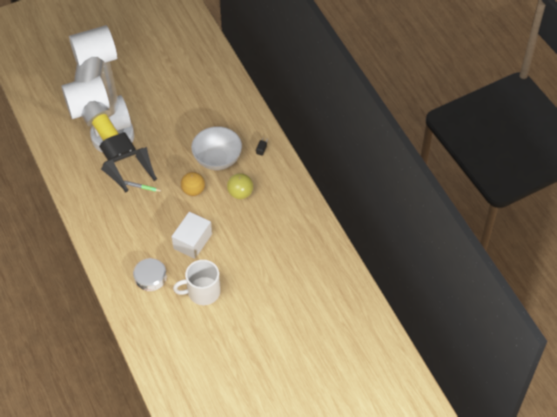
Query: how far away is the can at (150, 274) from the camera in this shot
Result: roughly 9.9ft
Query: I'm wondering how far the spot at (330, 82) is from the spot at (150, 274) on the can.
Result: roughly 2.5ft
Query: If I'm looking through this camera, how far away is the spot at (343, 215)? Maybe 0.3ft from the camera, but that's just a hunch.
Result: roughly 11.9ft
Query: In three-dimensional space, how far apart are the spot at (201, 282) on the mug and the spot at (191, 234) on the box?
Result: roughly 0.4ft
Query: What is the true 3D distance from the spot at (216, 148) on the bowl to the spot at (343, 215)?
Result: roughly 1.8ft
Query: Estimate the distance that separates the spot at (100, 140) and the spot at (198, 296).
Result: roughly 1.9ft
